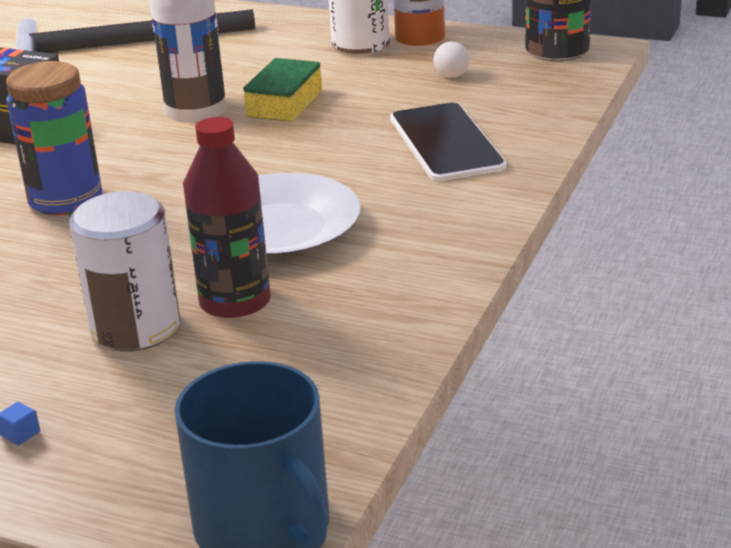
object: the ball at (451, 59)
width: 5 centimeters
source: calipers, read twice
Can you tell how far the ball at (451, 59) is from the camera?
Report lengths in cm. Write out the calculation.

Physical span = 5.0 cm (given)
Edges: (434, 59), (469, 59)
Apparent span = 469 - 434 = 35 px
Focal length: about 1370 px
Depth = focal length * physical span / apparent span = 1370 * 5.0 / 35 = 195.7 cm
